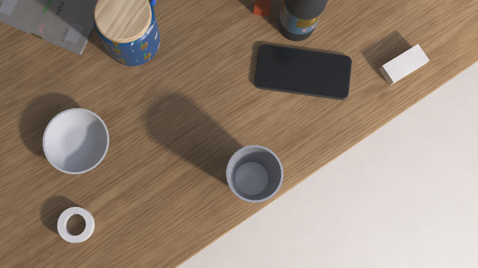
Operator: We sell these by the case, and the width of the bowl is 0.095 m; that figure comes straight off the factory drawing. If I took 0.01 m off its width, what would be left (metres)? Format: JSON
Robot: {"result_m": 0.085}
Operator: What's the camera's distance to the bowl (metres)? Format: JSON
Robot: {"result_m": 1.059}
